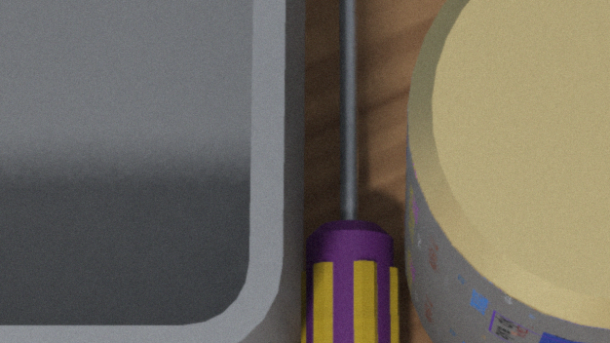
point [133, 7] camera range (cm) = 44
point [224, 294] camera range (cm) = 42
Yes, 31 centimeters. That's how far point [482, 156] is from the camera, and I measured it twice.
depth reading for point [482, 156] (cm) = 31
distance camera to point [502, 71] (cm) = 31
